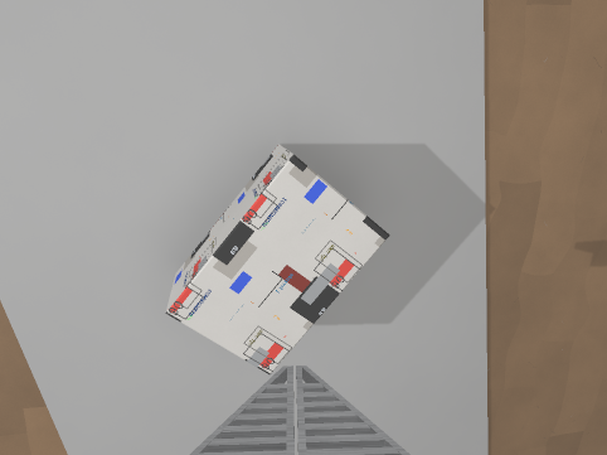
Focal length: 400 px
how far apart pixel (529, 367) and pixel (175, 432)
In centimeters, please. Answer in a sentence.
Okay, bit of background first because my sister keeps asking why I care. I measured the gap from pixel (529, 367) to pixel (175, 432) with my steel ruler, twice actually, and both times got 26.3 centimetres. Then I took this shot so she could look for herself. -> It's 26.3 centimetres.
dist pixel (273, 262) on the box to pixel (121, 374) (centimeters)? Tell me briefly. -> 13.3 centimetres
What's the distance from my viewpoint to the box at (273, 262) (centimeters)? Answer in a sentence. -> That's 19 centimetres.
